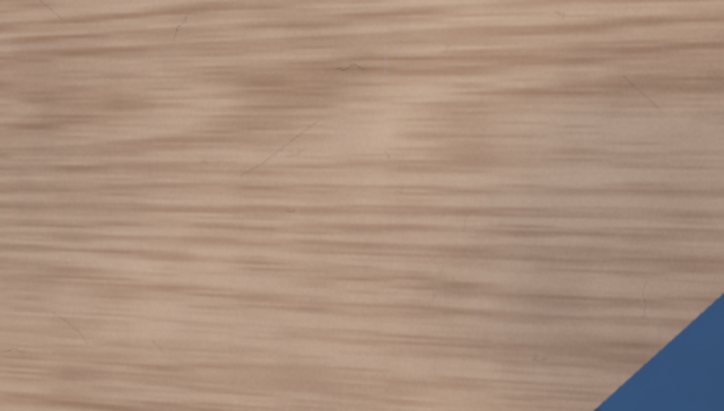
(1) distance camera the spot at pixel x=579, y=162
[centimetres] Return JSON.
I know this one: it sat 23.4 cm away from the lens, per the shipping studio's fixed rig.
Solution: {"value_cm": 23.4}
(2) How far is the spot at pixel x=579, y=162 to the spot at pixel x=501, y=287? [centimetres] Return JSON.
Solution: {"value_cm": 4.1}
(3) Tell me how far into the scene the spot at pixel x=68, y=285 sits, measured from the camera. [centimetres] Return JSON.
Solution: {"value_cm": 27.7}
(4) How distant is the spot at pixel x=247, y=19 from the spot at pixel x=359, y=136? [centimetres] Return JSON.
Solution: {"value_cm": 5}
